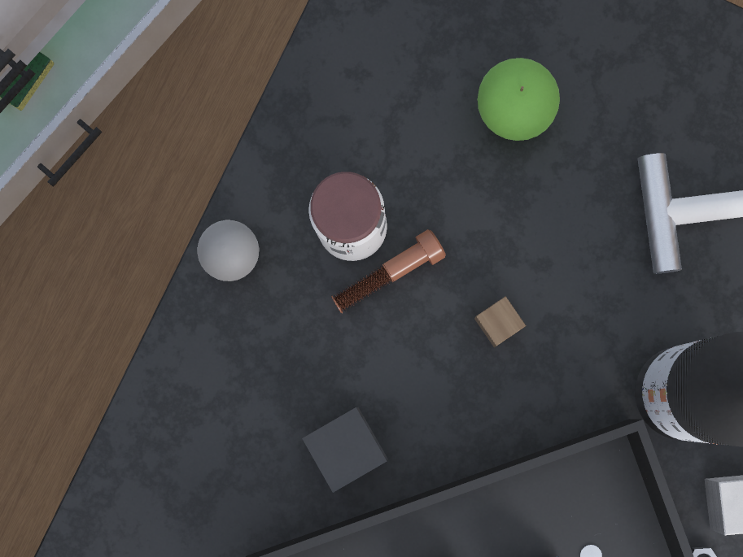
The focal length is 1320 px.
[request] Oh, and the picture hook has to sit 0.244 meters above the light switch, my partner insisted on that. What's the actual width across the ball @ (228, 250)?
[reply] 0.055 meters
